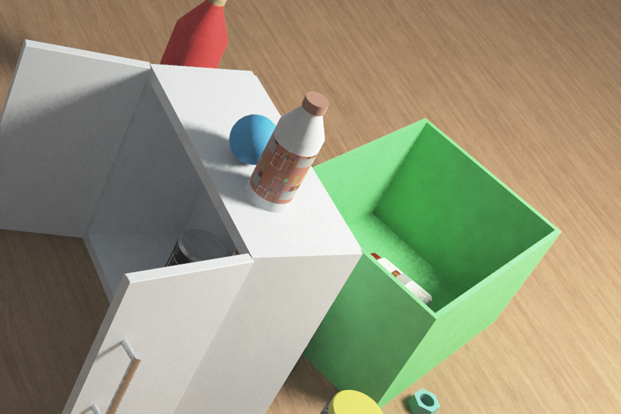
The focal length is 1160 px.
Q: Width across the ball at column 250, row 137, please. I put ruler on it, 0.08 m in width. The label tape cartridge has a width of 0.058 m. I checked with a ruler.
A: 0.08 m.
